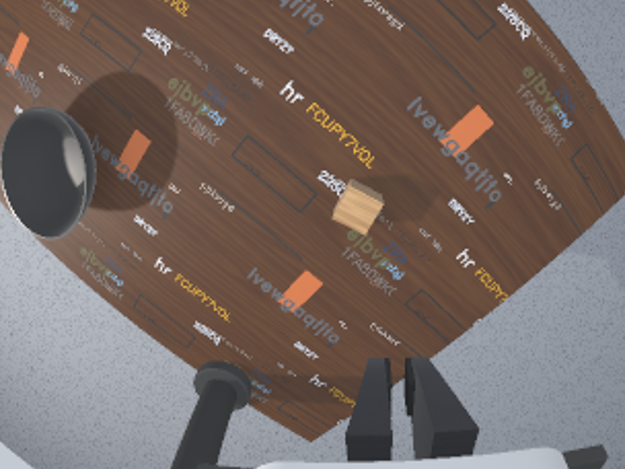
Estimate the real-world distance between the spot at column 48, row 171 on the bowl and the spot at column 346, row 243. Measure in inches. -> 16.6 inches
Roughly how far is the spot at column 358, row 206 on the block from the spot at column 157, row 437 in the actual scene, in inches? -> 93.4 inches
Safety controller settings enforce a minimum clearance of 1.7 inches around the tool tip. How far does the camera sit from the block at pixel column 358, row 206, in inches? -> 14.5 inches
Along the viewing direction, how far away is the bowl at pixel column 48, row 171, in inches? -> 16.9 inches
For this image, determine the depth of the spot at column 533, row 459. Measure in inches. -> 2.5 inches
